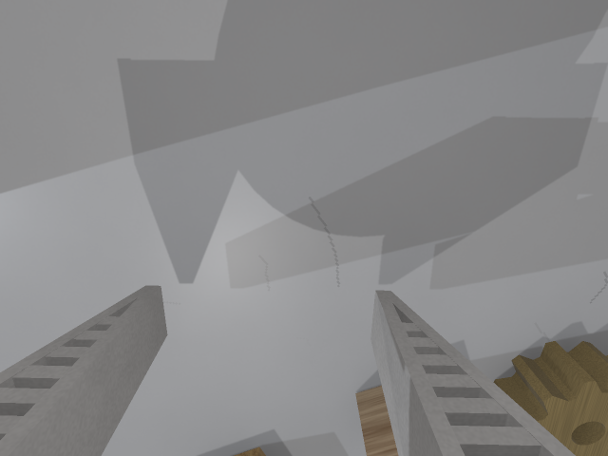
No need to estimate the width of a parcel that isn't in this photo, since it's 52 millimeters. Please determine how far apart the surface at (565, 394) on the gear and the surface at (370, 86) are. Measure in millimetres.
116
